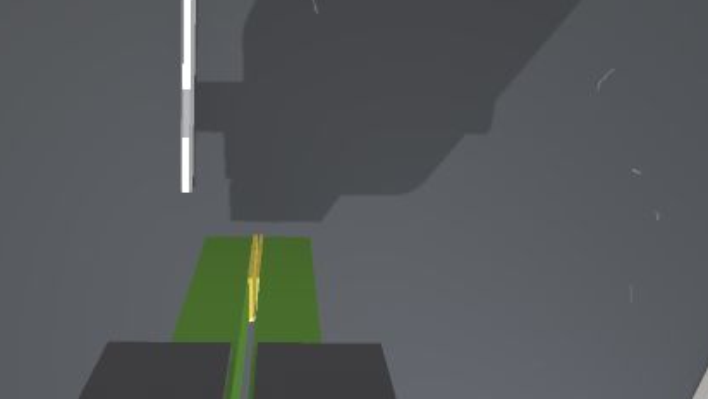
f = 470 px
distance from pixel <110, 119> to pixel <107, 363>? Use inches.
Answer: Estimated: 3in.
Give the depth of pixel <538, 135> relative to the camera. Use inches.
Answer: It's roughly 6in from the lens.
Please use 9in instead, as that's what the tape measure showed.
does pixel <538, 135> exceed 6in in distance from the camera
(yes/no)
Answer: Yes.
